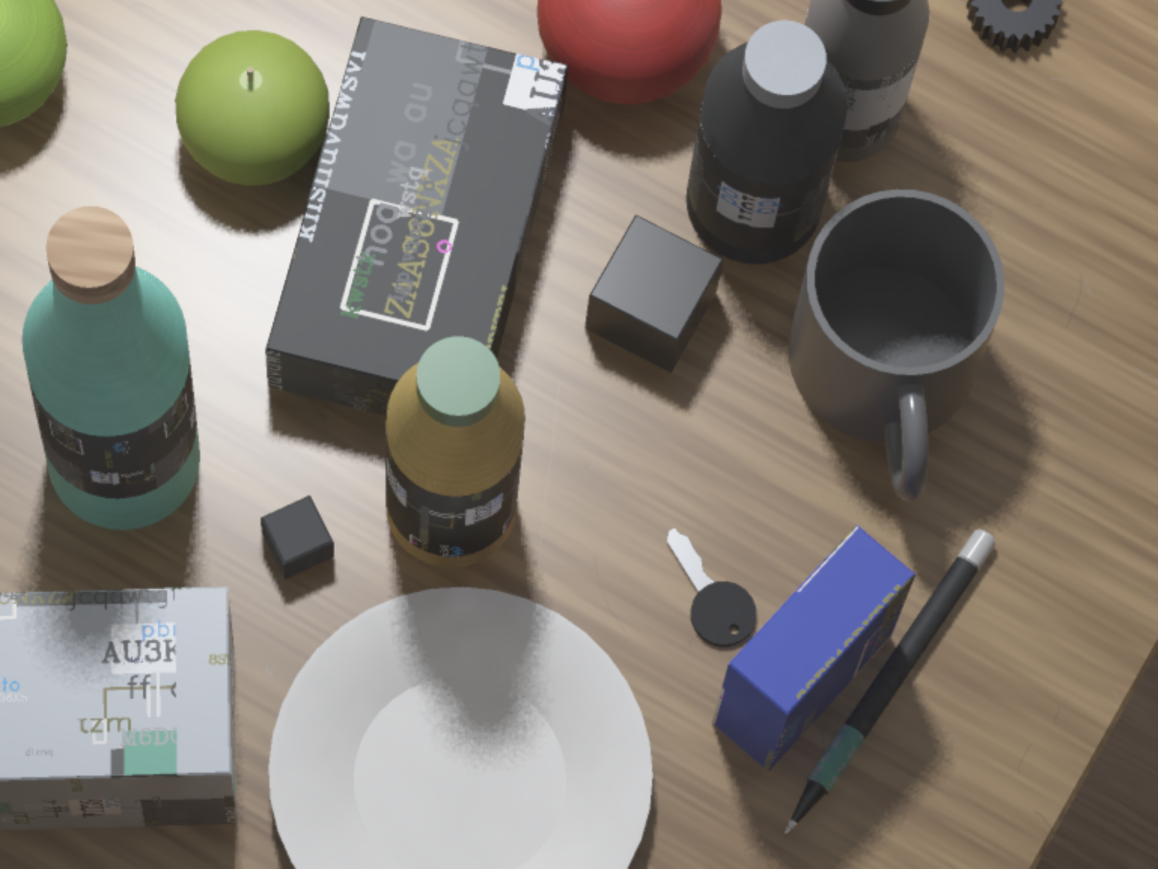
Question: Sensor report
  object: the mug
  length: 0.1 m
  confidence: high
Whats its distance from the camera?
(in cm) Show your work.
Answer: Actual span: about 10.0 cm, as given
Opposite edges: (845, 432), (939, 197)
Span in pixels = sqrt((939 - 845)^2 + (432 - 197)^2) = 253 px
Focal length: about 4500 px
Depth = focal length * actual span / span in pixels = 4500 * 10.0 / 253 = 177.9 cm
